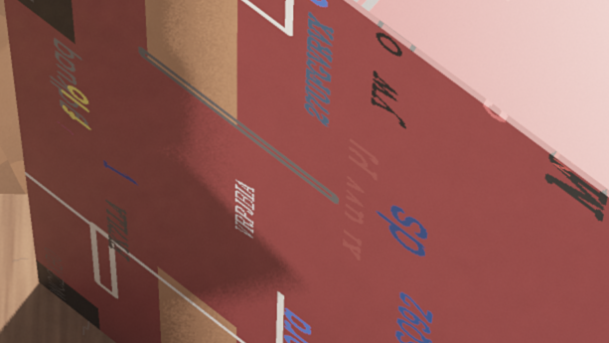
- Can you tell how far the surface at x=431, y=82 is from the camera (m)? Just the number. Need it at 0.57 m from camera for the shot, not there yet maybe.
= 0.716
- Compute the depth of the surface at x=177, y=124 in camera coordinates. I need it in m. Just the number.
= 0.831
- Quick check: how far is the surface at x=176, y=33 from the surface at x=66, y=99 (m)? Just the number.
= 0.086
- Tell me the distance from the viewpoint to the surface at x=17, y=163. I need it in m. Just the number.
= 1.011
